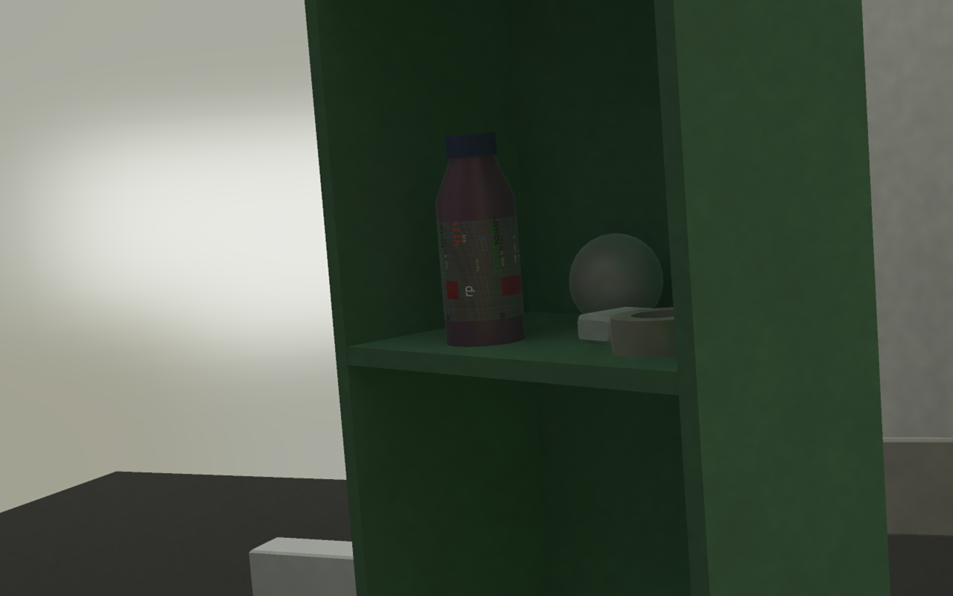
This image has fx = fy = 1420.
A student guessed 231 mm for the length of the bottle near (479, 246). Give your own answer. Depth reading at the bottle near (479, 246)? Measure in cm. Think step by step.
True span ≈ 12.3 cm
Endpoints: (470, 134), (486, 346)
Span in pixels = √((486 − 470)² + (346 − 134)²) = 213 px
Distance from the camera = focal length × true span / span in pixels = 1420 × 12.3 / 213 = 82.0 cm
